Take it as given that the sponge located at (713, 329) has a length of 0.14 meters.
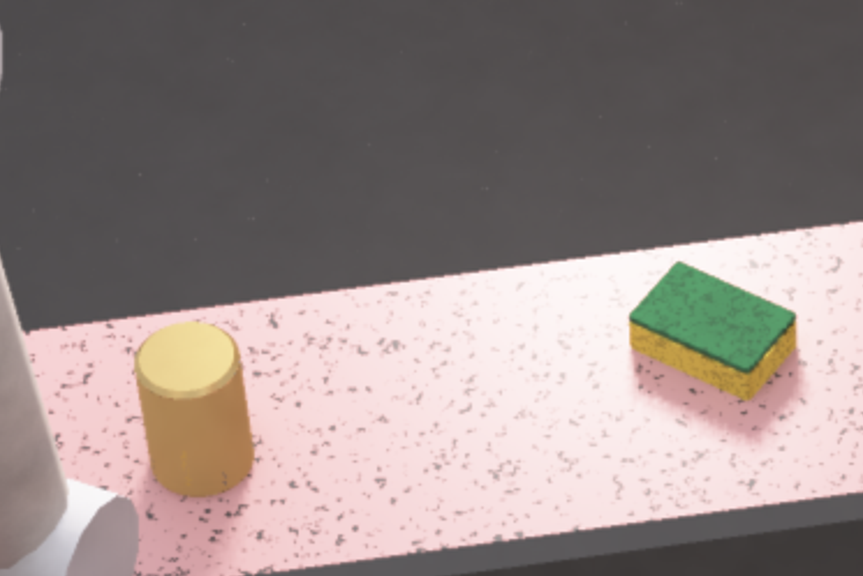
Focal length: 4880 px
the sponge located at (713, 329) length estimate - 0.14 meters.
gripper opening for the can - 0.09 meters.
